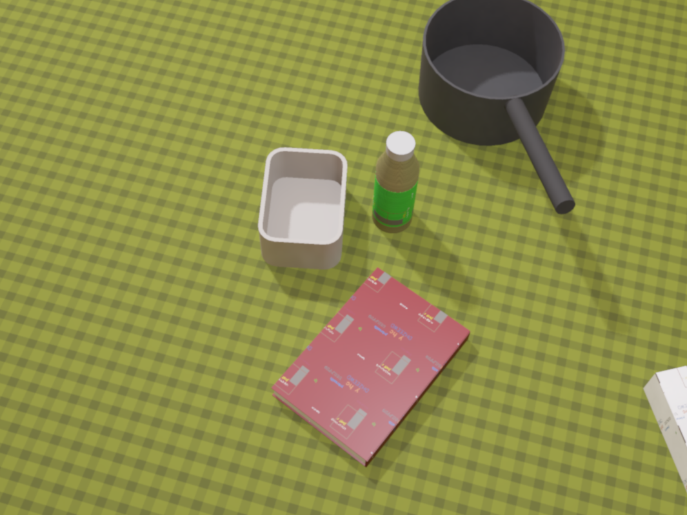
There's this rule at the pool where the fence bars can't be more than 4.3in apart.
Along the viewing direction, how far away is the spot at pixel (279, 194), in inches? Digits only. 45.3
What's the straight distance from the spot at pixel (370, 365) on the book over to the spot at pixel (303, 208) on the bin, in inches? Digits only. 8.8
